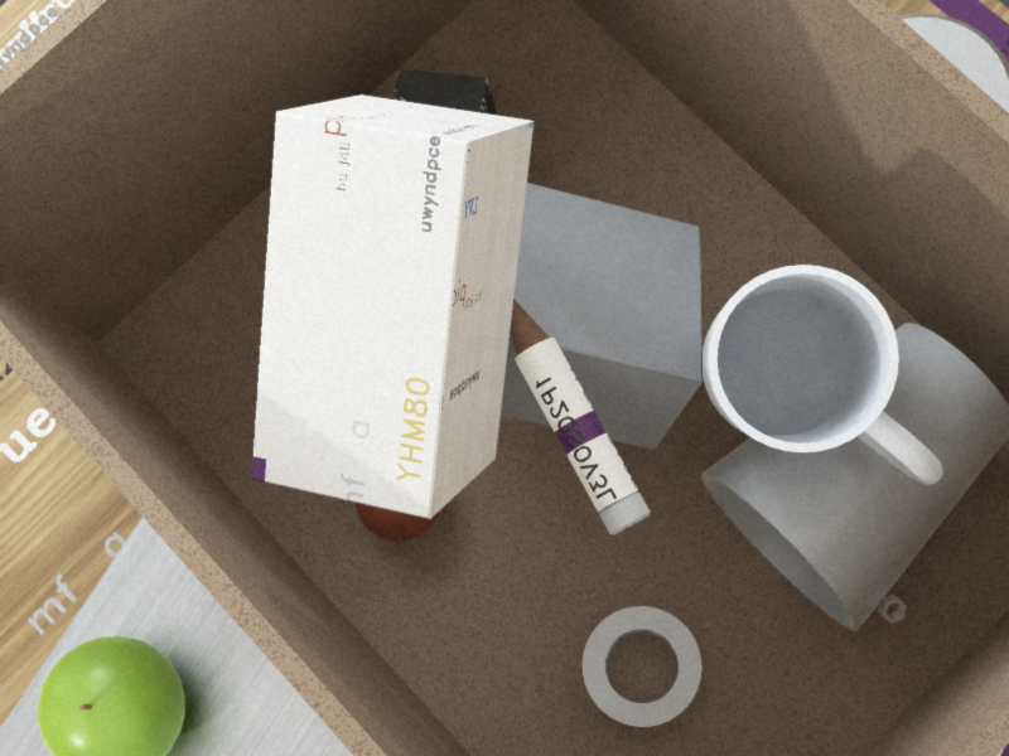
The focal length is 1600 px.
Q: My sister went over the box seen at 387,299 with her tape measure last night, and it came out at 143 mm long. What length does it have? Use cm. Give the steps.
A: Actual size = 14.3 cm, as given
So the length is 14.3 cm.
